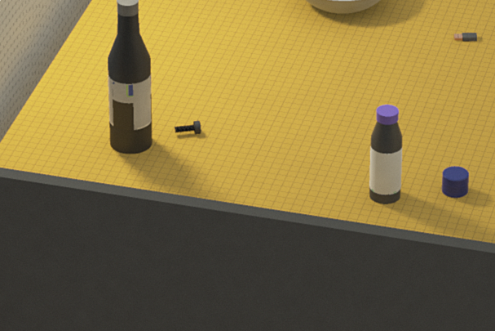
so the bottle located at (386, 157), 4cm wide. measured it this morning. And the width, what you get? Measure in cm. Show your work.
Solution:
True size ≈ 4.0 cm (your figure)
So the width is 4.0 cm.
